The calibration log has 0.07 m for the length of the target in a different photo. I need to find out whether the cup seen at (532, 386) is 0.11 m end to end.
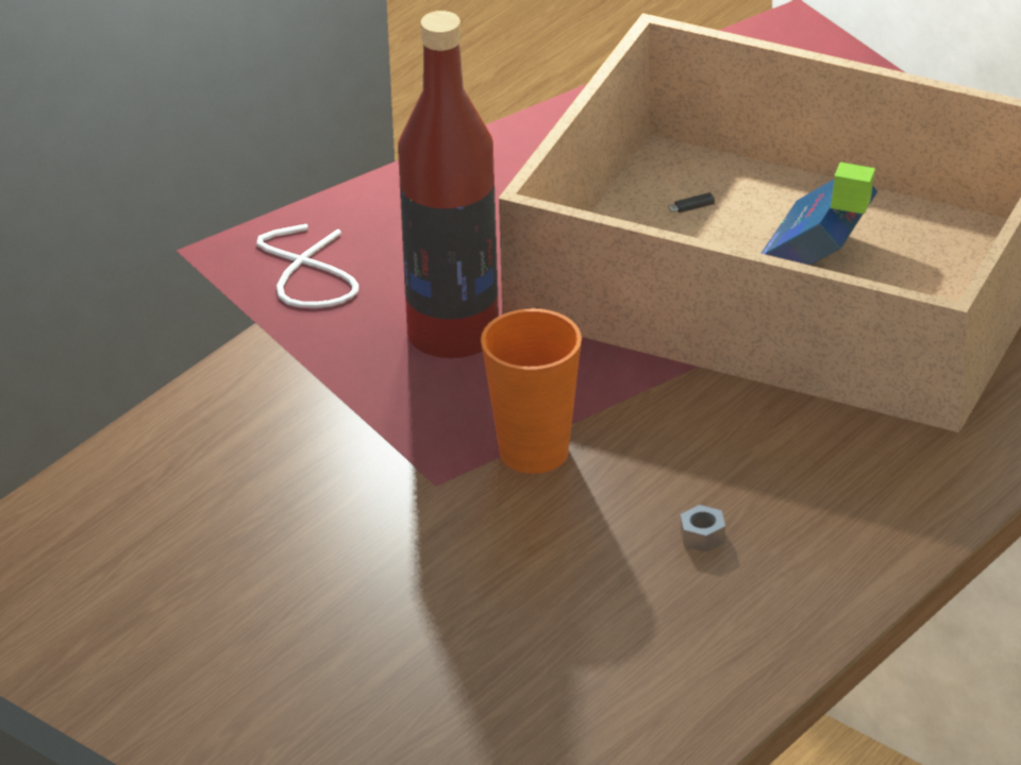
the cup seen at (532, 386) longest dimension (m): 0.13
